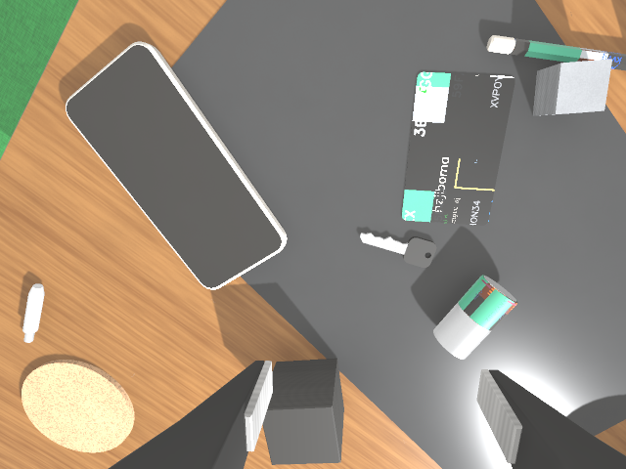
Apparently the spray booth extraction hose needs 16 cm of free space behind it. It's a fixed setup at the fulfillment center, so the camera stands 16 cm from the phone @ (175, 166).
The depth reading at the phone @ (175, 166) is 16 cm.
